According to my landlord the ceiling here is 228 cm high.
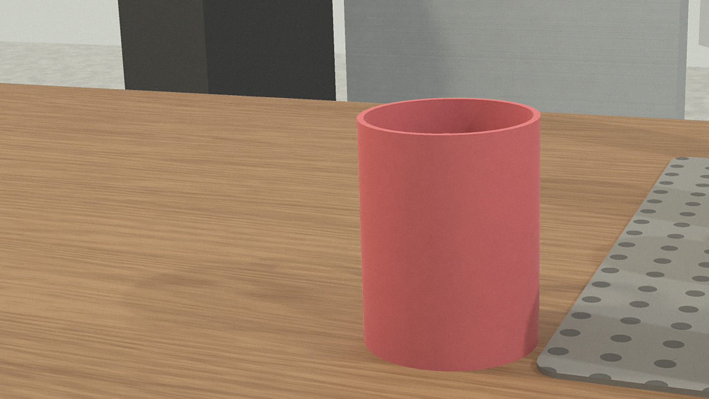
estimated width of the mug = 8.1 cm
